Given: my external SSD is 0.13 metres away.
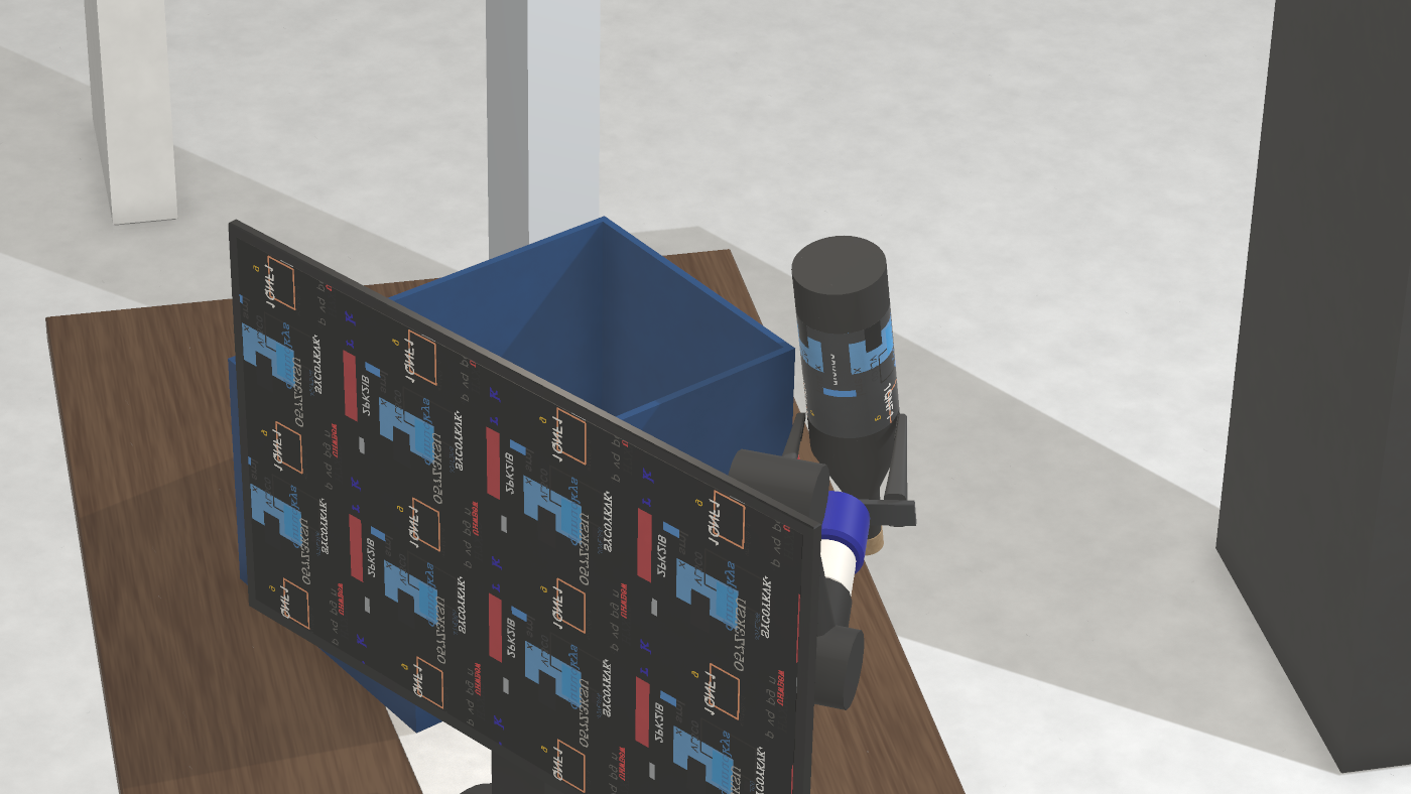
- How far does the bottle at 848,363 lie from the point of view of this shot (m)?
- ~3.22 metres
